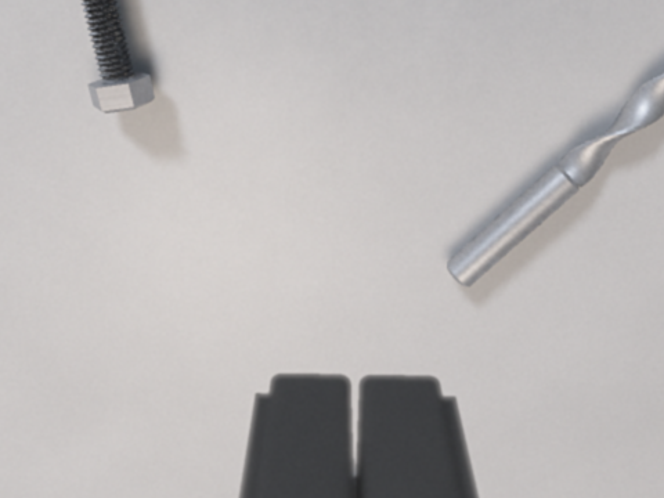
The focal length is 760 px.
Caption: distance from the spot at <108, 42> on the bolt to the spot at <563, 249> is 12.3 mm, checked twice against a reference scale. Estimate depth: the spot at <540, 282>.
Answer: I'd say 20.2 centimetres.
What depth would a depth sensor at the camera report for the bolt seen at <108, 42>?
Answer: It's 16.4 centimetres away.
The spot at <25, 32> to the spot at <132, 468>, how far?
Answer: Looks like 12.7 centimetres.
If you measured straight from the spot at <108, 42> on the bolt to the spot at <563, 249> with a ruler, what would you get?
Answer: About 12.3 centimetres, going by the photo. Is 12.3 mm a typo?
